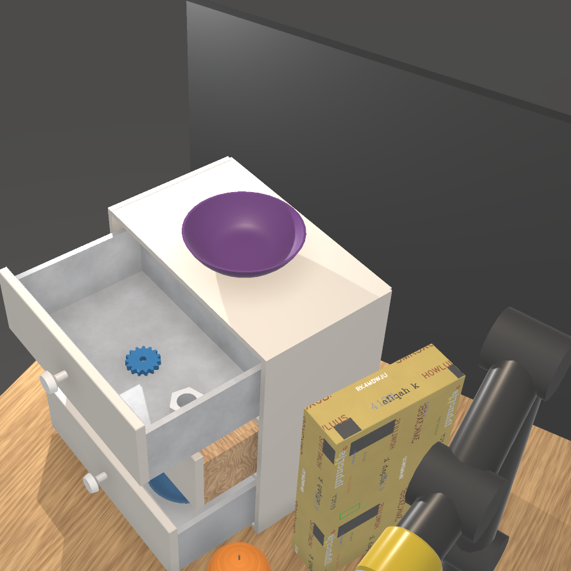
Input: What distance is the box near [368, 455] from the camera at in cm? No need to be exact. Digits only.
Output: 118
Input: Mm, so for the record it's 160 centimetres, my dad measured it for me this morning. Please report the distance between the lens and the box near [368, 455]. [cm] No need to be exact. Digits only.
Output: 160
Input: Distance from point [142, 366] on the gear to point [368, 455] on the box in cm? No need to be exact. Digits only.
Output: 41
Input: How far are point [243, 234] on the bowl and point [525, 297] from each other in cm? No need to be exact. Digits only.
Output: 77
